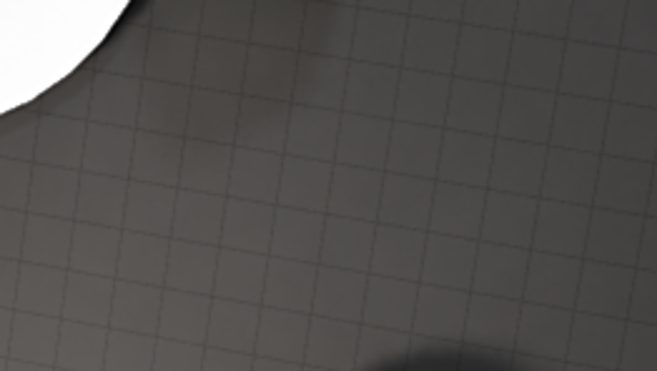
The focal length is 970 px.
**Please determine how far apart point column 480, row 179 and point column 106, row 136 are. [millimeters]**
142 mm

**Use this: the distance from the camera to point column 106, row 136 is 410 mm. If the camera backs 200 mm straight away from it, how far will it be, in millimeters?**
610 mm

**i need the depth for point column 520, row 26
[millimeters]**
366 mm

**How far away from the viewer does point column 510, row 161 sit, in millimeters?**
370 mm

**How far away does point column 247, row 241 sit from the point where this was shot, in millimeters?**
398 mm

